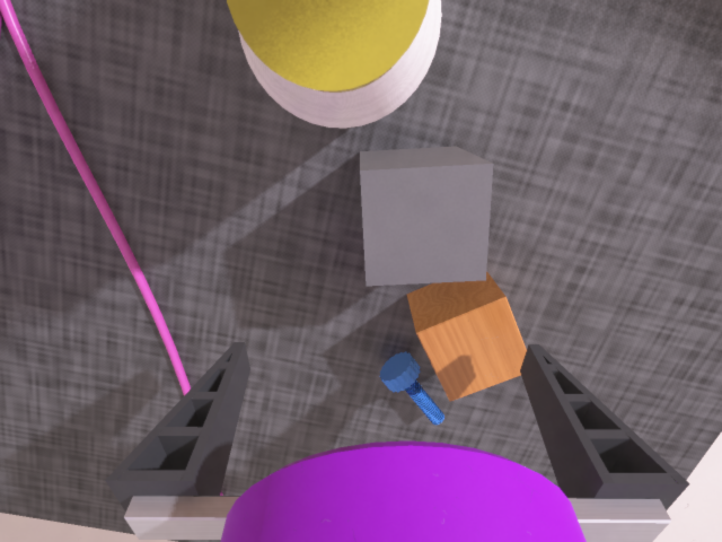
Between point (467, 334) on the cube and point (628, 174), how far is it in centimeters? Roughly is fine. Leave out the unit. 10
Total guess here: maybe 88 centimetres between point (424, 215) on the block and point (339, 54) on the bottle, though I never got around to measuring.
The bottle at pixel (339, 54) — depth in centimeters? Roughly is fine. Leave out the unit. 6
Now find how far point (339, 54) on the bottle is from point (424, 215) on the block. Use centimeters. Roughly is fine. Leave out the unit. 8
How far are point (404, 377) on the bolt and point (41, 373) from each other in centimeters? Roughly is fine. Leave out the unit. 19
